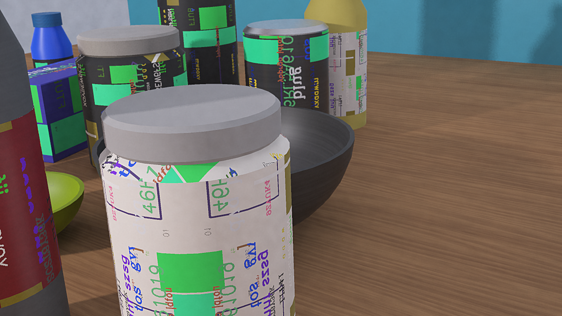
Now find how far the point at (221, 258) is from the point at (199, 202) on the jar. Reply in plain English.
Straight-line distance, the point at (199, 202) on the jar to the point at (221, 258): 0.025m.
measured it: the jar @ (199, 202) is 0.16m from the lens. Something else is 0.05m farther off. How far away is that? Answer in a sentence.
Going by the figure you gave, it's 0.21m.
